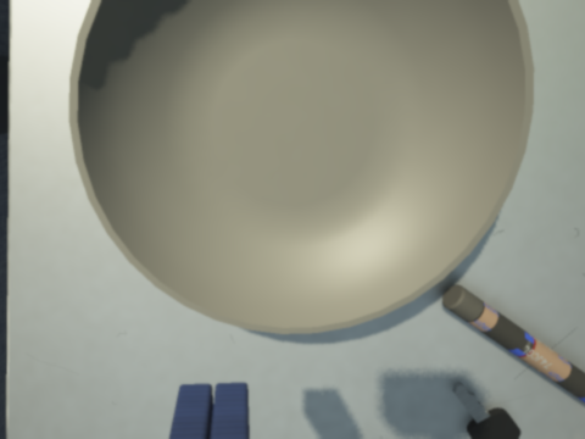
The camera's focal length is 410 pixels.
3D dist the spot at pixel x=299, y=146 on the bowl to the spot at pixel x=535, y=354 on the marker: 0.157 m
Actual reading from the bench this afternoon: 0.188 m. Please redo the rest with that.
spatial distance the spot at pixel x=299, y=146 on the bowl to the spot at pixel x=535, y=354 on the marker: 0.188 m
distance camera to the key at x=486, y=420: 0.284 m
